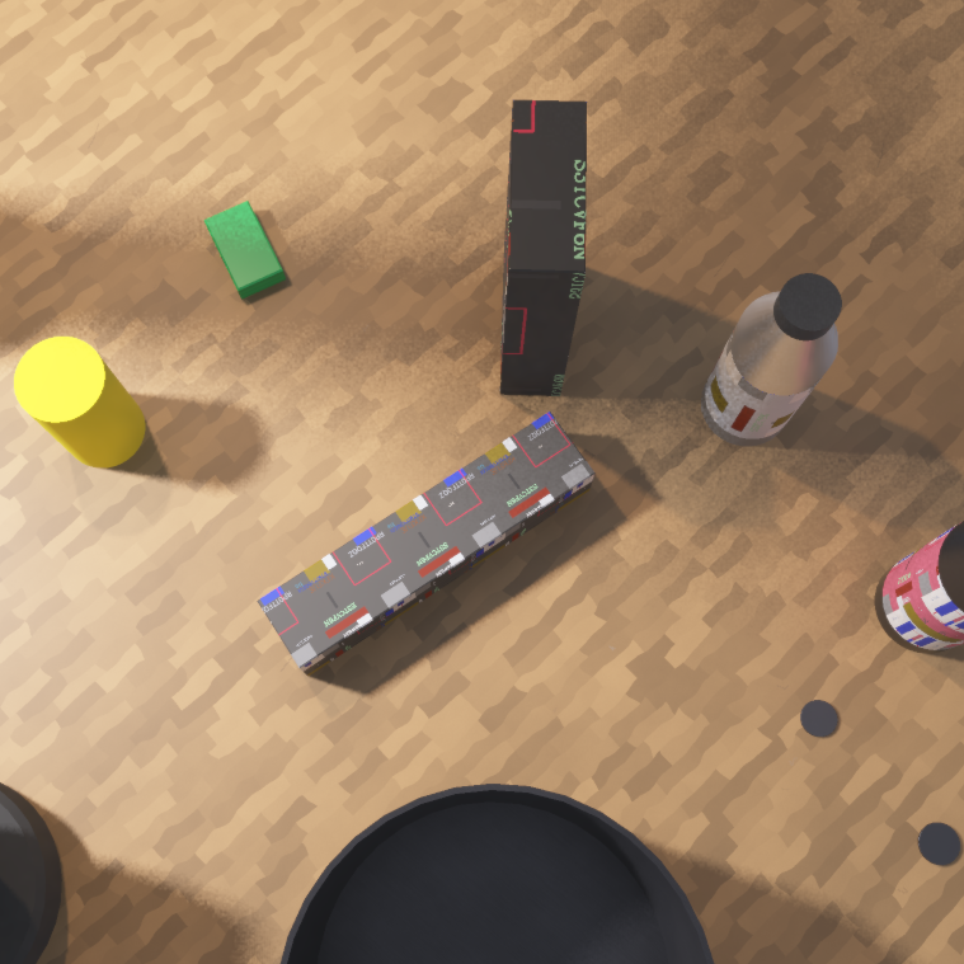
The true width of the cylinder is 4.6 centimetres.
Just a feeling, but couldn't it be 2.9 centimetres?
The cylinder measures 4.6 centimetres across.
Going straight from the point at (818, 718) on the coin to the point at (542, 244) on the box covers 31.3 centimetres.
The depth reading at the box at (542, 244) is 60 centimetres.
